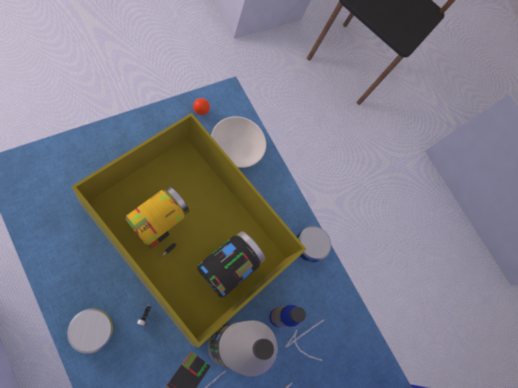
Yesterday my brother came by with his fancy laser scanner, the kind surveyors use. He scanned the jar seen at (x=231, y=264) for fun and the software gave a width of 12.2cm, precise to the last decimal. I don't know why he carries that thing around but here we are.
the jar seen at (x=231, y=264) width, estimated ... 12.2cm
